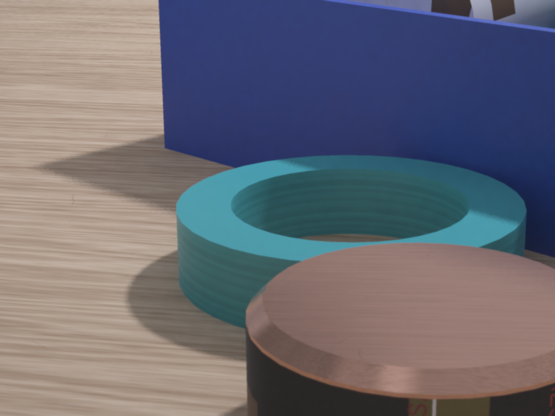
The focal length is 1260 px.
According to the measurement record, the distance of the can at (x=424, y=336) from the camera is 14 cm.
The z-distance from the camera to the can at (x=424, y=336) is 14 cm.
